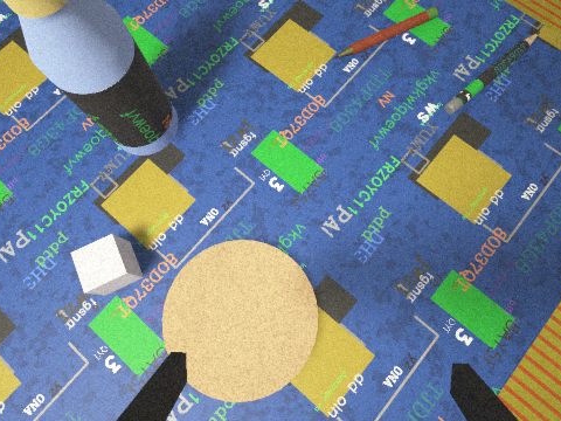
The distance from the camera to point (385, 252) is 27.1 cm.
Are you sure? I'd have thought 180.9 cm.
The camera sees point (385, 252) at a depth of 27.1 cm.
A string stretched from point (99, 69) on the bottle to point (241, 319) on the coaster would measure 17 cm.
